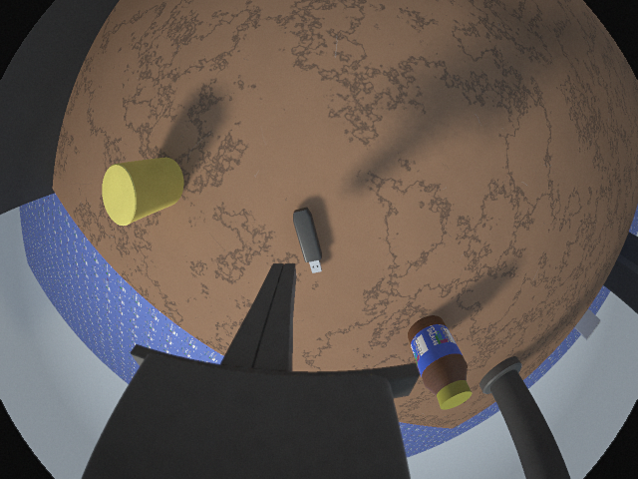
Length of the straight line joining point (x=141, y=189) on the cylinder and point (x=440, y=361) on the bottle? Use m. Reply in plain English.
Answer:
Looks like 0.272 metres.
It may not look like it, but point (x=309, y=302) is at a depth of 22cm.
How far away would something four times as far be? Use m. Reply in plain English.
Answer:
That would be 0.88 metres.
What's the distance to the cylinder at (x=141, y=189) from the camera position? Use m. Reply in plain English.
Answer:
The depth is 0.123 metres.
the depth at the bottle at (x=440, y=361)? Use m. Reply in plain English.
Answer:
The camera is 0.164 metres from the bottle at (x=440, y=361).
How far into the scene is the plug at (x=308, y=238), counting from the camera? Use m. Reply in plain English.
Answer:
0.18 metres from the camera.
